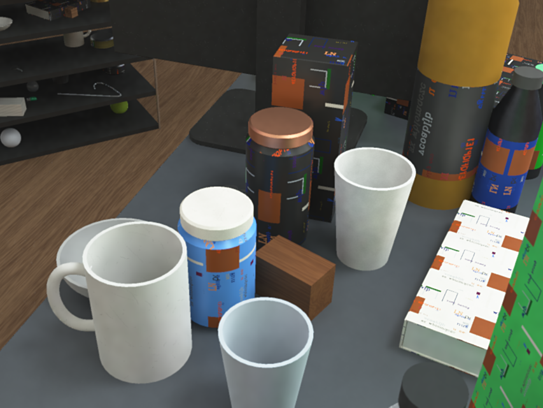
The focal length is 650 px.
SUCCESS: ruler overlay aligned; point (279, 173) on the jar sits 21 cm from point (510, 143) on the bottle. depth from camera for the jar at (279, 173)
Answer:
50.5 cm.
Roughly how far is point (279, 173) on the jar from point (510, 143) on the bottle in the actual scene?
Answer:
21 cm.
